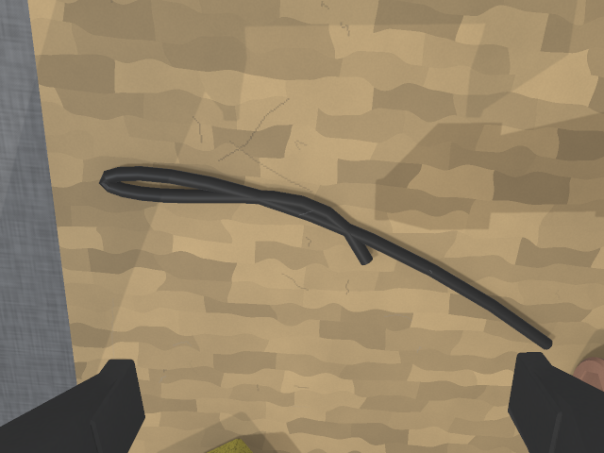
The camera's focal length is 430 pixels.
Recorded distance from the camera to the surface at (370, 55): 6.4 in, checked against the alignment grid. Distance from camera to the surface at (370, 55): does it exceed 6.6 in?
no
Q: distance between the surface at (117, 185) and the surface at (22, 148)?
1.7 in
